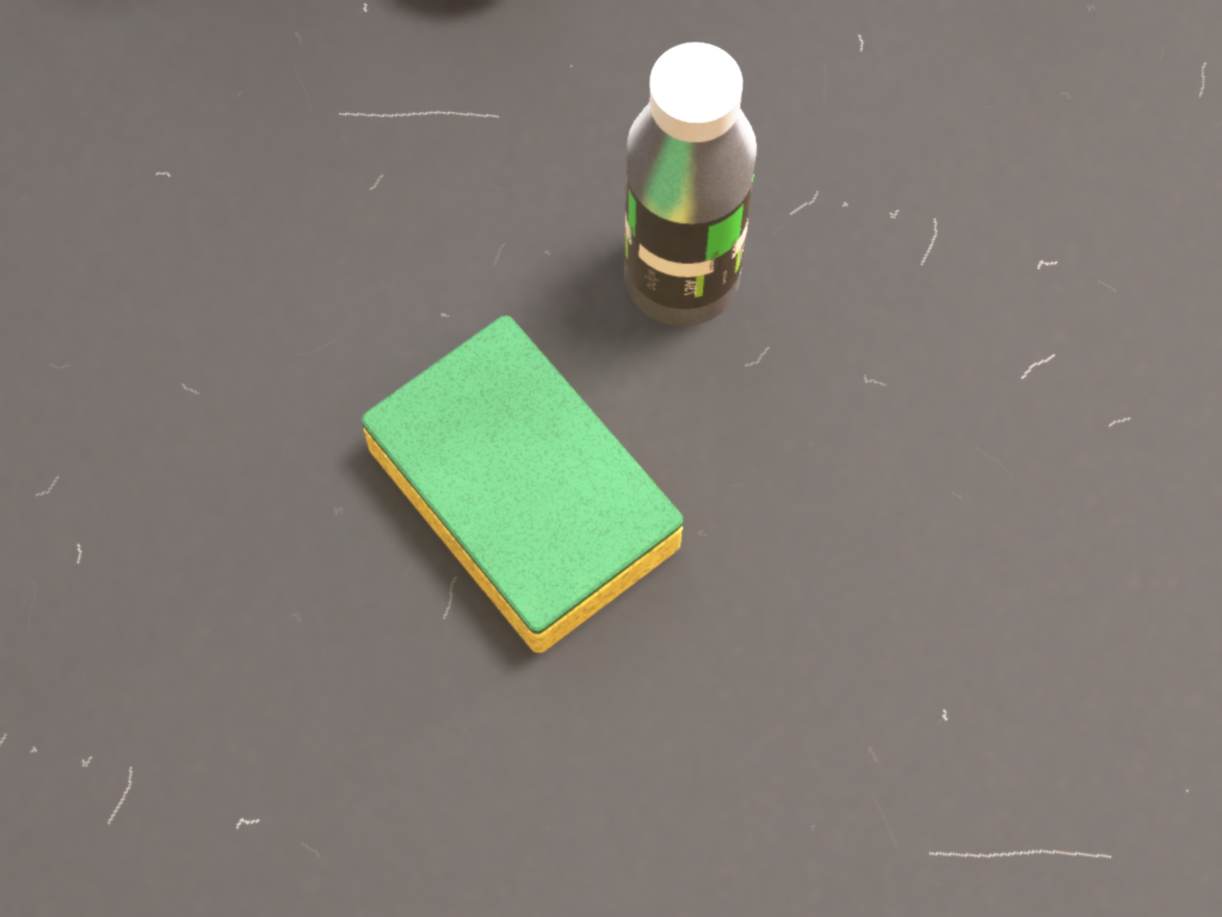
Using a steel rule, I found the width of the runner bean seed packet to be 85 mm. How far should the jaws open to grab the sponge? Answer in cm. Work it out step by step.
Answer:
Distance ≈ 80.3 cm
Opposite edges: (445, 543), (598, 418)
Apparent span = sqrt((598 - 445)^2 + (543 - 418)^2) = 198 px
Focal length ≈ 2230 px
True span = distance * apparent span / focal length = 80.3 * 198 / 2230 = 7.1 cm
